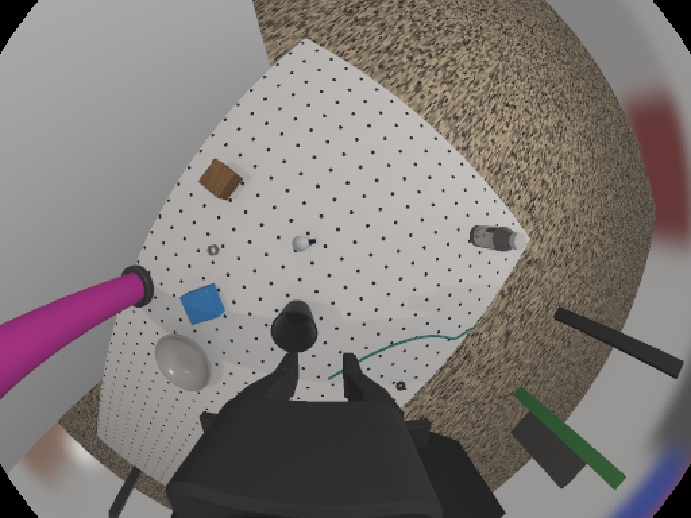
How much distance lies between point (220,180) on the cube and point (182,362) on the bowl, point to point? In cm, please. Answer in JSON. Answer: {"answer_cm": 39.8}
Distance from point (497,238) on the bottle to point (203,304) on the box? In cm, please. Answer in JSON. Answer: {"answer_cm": 53.6}
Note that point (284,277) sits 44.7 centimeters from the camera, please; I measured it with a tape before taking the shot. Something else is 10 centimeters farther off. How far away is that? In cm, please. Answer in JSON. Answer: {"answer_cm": 54.7}
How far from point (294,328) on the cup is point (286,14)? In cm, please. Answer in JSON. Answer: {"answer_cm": 197.5}
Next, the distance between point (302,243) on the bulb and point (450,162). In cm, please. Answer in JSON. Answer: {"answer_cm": 33.2}
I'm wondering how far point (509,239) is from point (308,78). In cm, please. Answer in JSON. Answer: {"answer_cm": 47.5}
